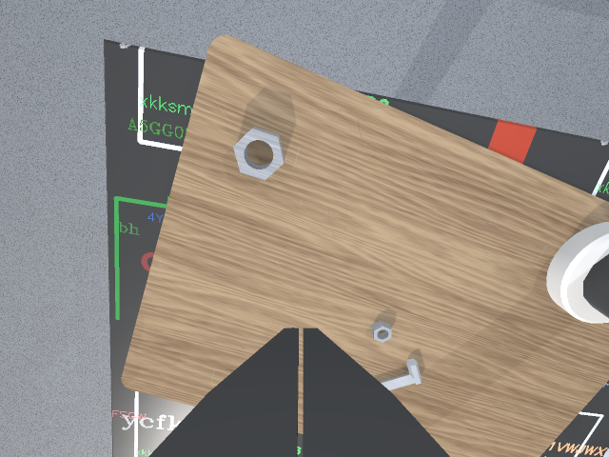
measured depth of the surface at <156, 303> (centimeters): 30
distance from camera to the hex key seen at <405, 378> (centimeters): 33
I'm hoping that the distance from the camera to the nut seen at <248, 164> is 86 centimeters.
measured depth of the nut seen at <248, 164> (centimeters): 24
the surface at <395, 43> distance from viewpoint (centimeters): 94
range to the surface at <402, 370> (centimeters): 33
